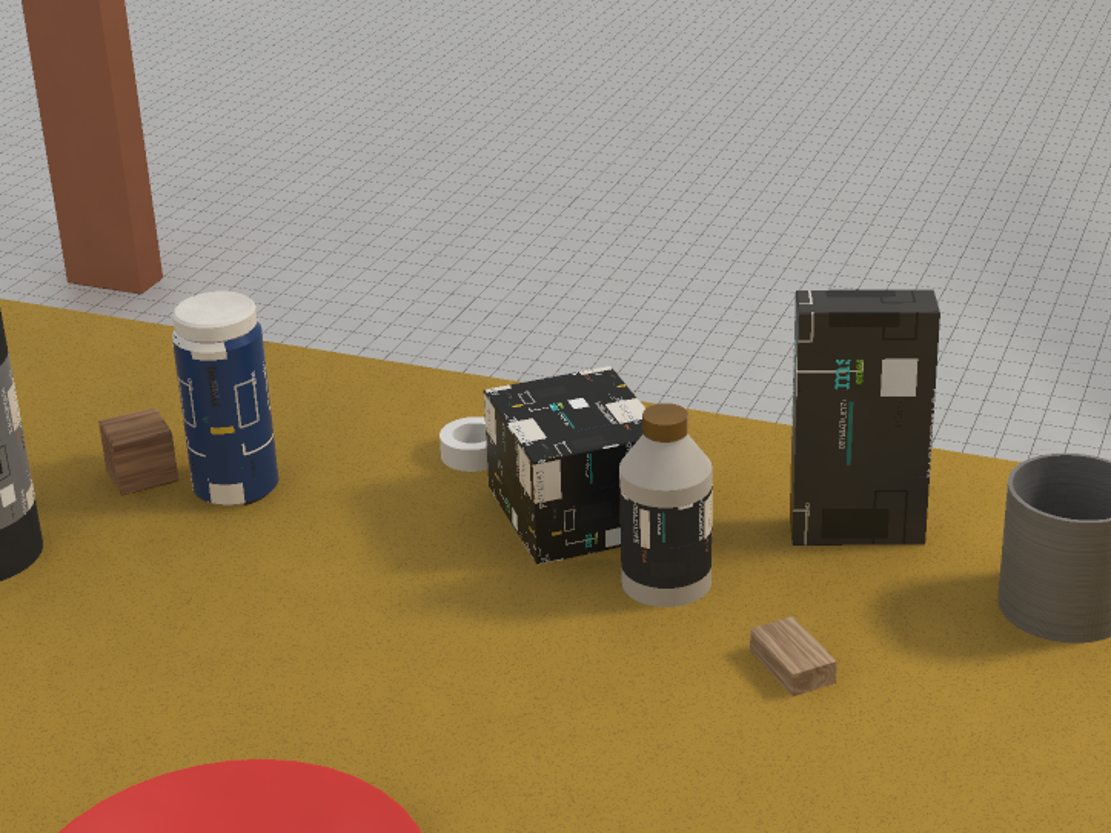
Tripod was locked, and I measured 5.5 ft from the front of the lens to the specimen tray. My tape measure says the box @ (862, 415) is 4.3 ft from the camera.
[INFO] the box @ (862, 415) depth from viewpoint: 4.3 ft
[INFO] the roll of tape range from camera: 4.8 ft
